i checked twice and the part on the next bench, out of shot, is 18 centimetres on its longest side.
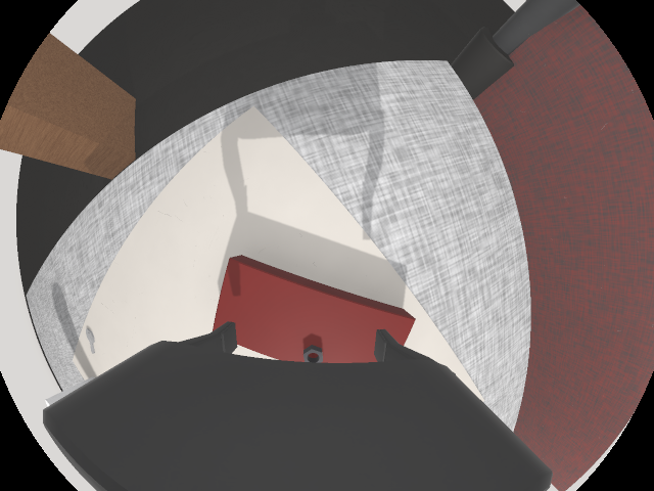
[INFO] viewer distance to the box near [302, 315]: 14.2 centimetres
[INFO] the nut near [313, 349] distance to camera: 13.6 centimetres
